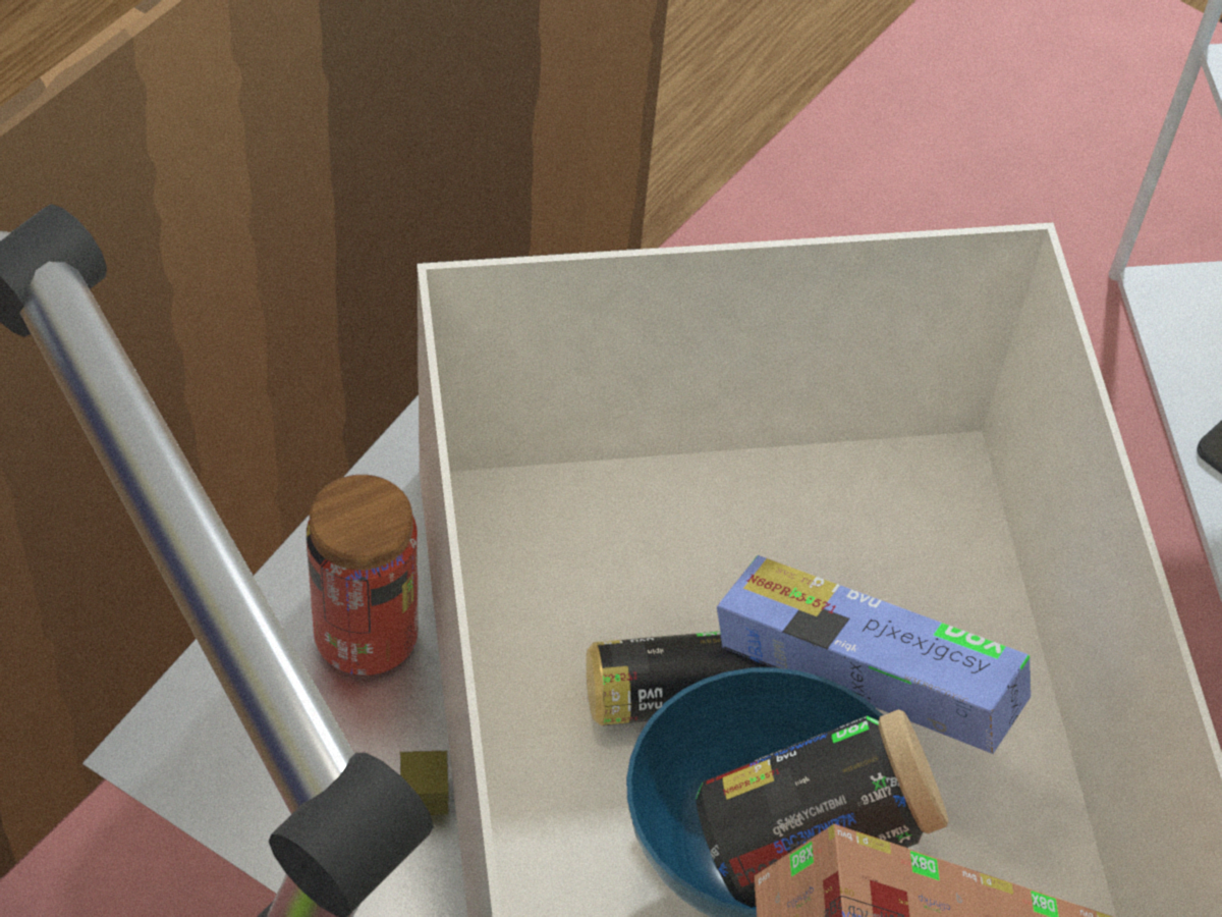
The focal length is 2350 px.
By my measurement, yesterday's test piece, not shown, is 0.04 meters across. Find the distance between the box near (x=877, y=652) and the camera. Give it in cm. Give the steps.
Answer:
Physical span ≈ 5.8 cm
Edge pixels: (857, 693), (891, 604)
Span in the image = √((891 − 857)² + (693 − 604)²) = 95 px
Depth = focal length × physical span / span in the image = 2350 × 5.8 / 95 = 143.5 cm
